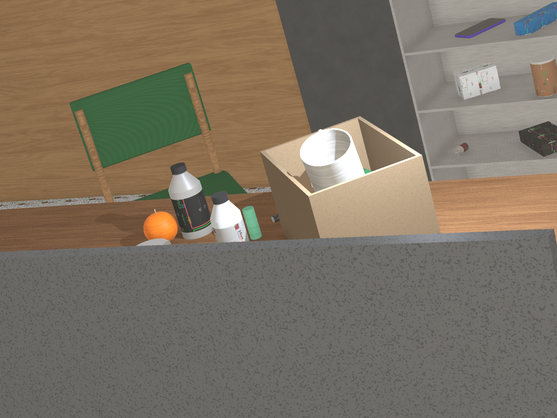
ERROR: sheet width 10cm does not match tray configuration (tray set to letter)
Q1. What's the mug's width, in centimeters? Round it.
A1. 9

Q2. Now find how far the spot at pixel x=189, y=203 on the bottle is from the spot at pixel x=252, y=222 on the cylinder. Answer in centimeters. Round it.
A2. 15

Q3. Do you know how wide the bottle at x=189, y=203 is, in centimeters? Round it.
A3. 6

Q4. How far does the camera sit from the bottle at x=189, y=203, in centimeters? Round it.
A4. 230

